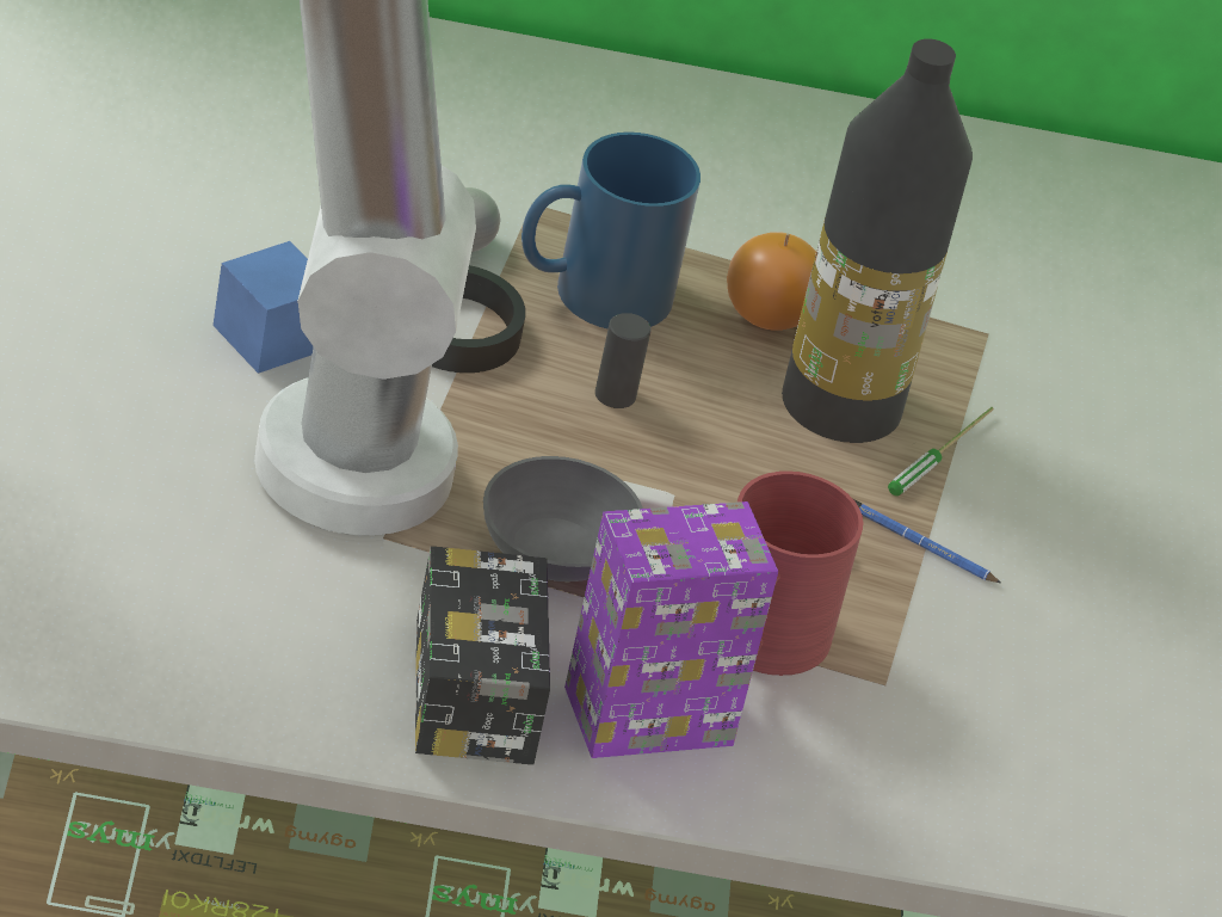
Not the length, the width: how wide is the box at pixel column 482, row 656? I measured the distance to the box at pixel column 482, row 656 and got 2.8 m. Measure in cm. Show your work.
Distance from the camera ≈ 280.0 cm (from the question)
Edges: (417, 649), (549, 662)
Size in the image = √((549 - 417)² + (662 - 649)²) = 133 px
Focal length ≈ 4400 px
Physical size = distance from the camera × size in the image / focal length = 280.0 × 133 / 4400 = 8.5 cm
